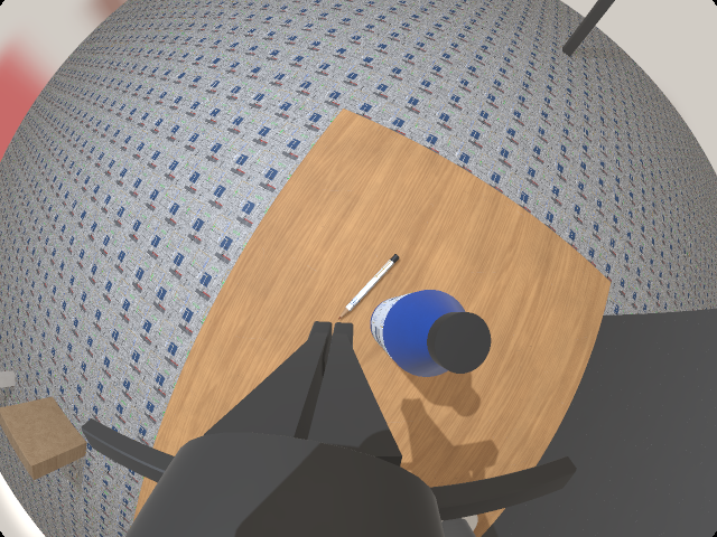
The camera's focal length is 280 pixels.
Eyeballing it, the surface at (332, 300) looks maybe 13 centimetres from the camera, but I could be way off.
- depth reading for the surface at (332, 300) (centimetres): 30.6
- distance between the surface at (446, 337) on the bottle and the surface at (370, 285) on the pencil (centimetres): 18.4
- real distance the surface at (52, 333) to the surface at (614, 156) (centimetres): 376.2
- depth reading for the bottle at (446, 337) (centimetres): 12.2
